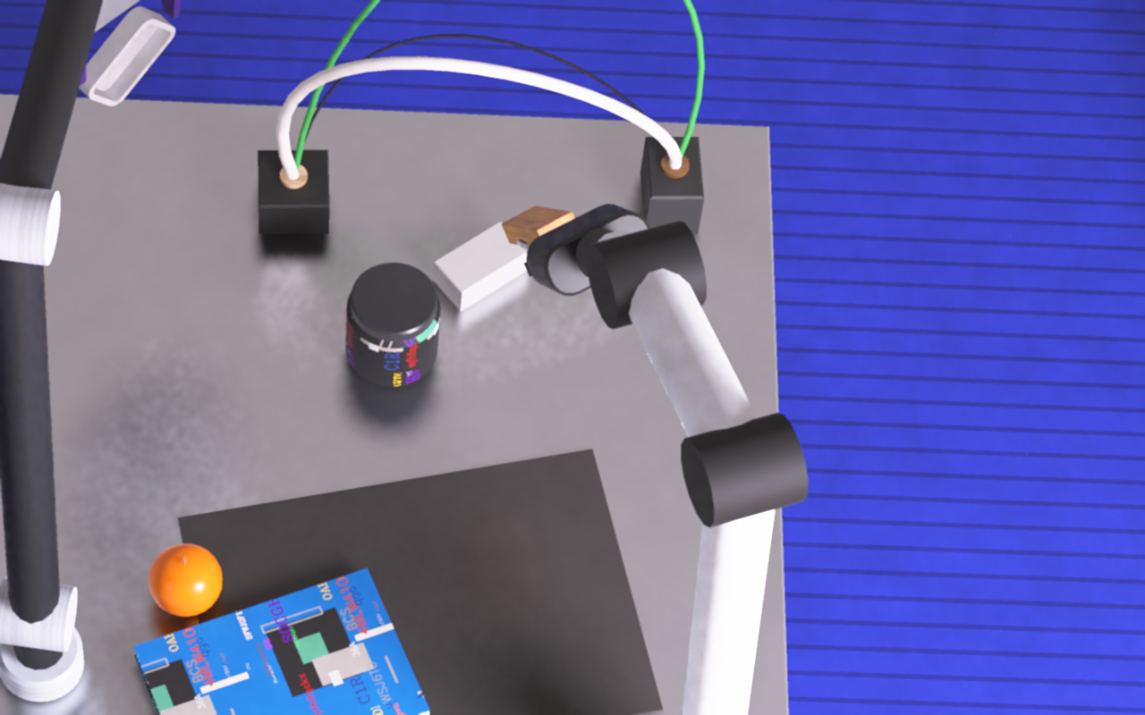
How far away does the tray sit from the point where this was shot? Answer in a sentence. The camera depth at the tray is 3.33 metres.
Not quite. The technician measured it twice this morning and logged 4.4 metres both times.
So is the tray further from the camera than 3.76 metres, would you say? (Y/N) Y
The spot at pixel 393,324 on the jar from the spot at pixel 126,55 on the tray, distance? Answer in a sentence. Measured point to point, the spot at pixel 393,324 on the jar and the spot at pixel 126,55 on the tray are 0.47 metres apart.
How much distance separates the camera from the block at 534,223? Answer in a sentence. The camera is separated from the block at 534,223 by 4.26 metres.
